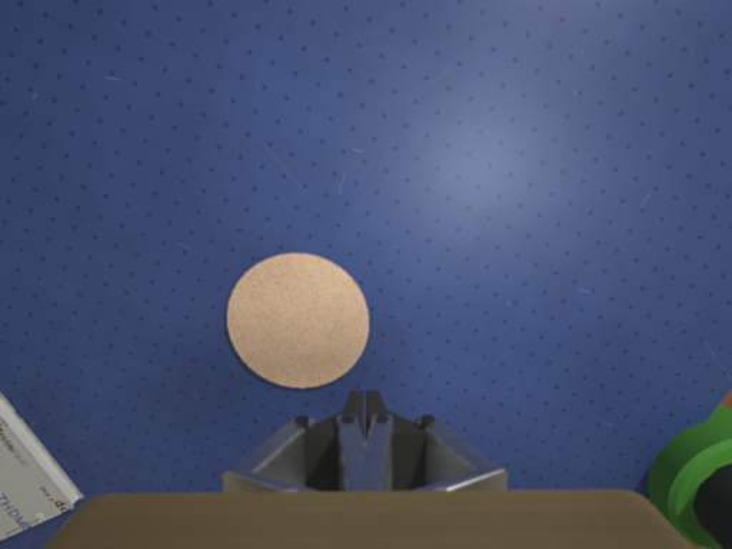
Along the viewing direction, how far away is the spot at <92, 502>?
73 mm
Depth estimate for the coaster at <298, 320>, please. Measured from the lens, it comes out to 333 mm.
333 mm
